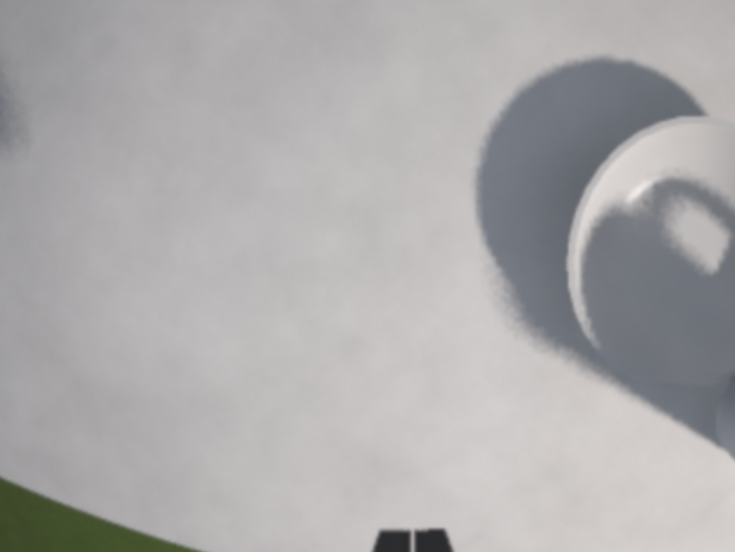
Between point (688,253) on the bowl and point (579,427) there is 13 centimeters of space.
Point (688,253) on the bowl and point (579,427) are 13 centimeters apart.
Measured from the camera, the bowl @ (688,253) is 30 centimeters away.
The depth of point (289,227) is 33 centimeters.
